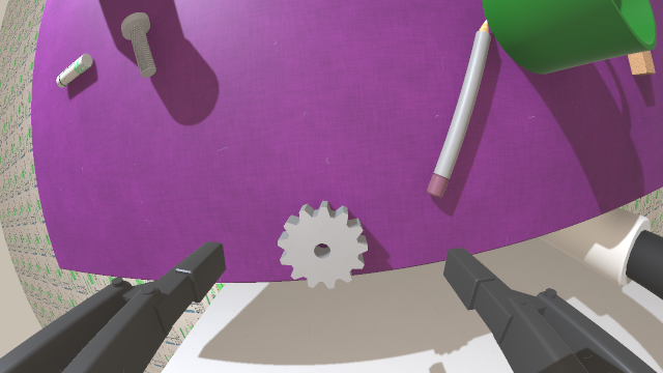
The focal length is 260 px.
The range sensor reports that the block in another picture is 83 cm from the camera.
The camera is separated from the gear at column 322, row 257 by 14.6 cm.
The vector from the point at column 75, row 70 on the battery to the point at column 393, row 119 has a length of 26.9 cm.
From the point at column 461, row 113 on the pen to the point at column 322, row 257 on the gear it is 11.8 cm.
